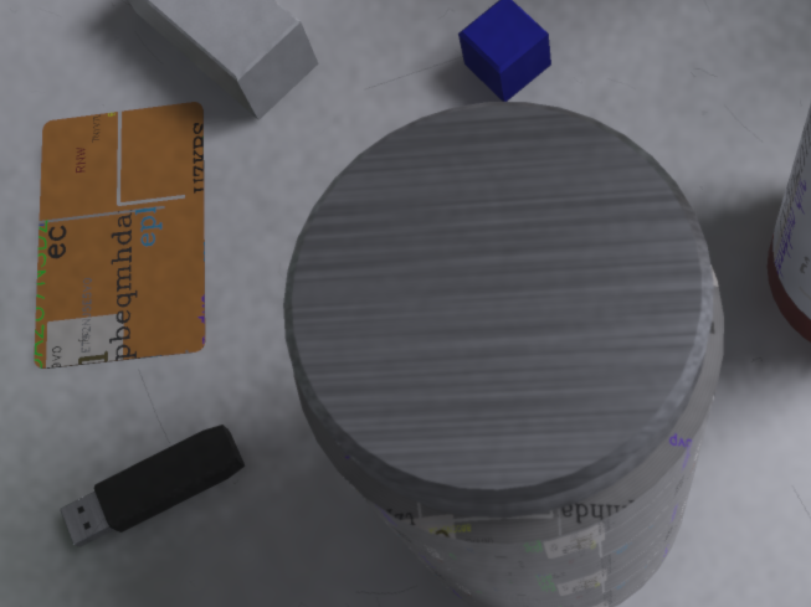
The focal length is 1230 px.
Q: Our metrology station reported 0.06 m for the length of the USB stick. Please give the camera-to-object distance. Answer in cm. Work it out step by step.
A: Physical size: about 6.0 cm (given)
Edge pixels: (67, 528), (235, 444)
Apparent size = sqrt((235 - 67)^2 + (528 - 444)^2) = 188 px
Distance from the camera = focal length * physical size / apparent size = 1230 * 6.0 / 188 = 39.3 cm
